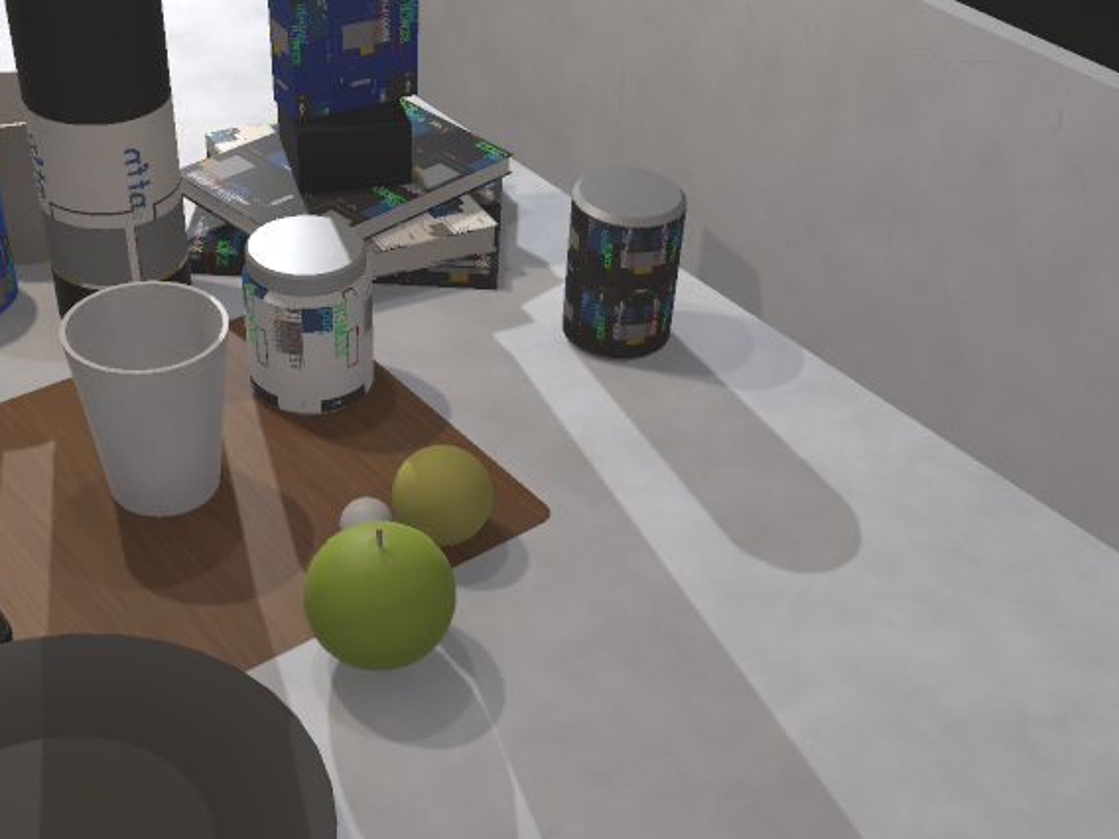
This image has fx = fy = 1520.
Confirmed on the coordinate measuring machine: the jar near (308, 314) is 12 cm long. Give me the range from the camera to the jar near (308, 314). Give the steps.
True size = 12.0 cm (given)
Endpoints: (305, 217), (310, 412)
Size in the image = √((310 − 305)² + (412 − 217)²) = 195 px
Distance from the camera = focal length × true size / size in the image = 1520 × 12.0 / 195 = 93.5 cm
